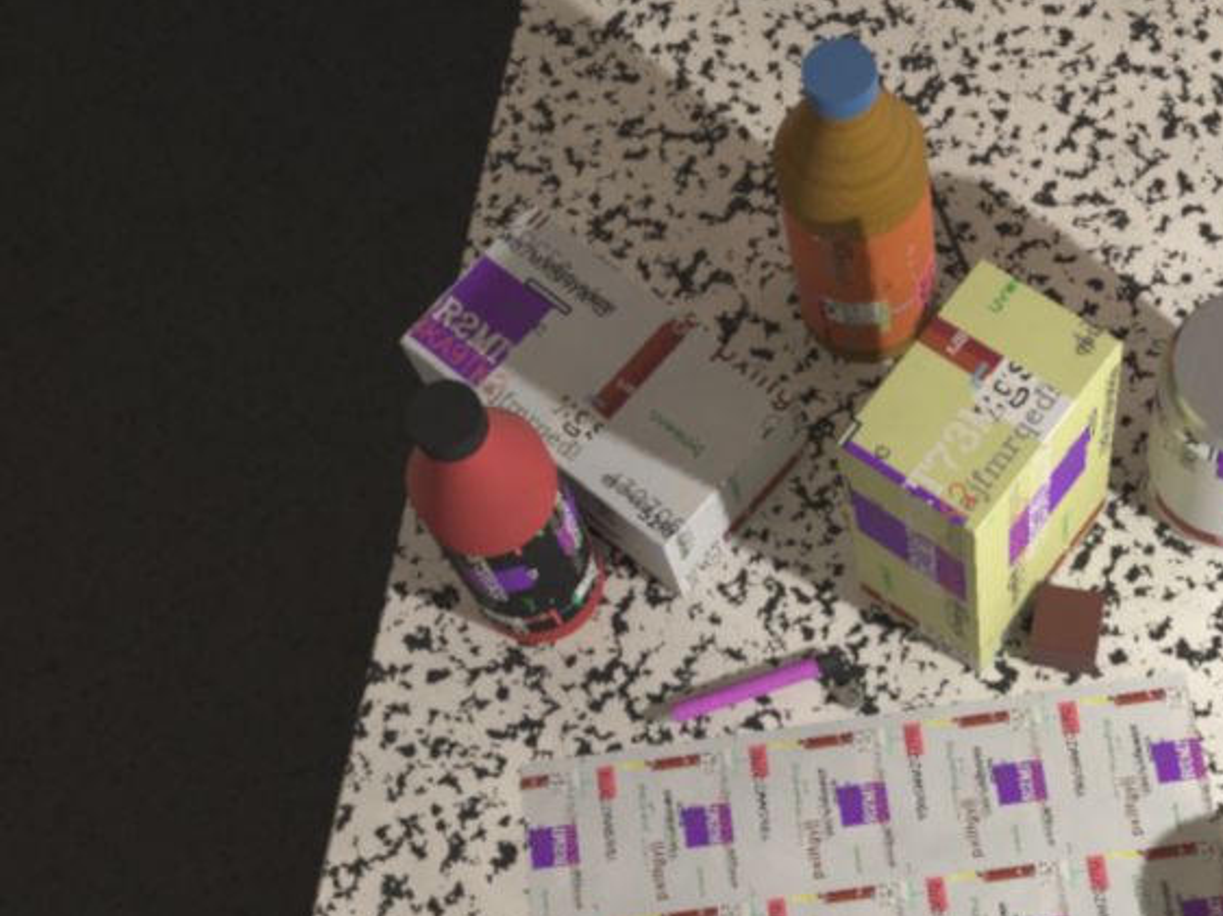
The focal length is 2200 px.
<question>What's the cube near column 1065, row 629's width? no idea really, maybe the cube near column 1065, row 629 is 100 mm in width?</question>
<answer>30 mm.</answer>
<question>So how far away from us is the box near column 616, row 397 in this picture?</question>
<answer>976 mm.</answer>
